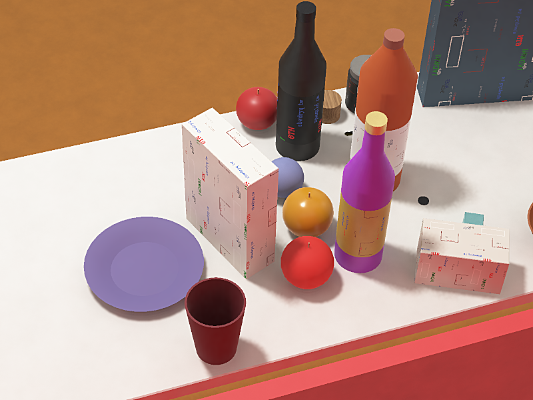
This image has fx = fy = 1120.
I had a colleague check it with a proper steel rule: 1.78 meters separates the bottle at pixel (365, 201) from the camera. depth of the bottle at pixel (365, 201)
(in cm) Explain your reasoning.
Depth = 178.0 cm (as stated)
Answer: 178.0 cm
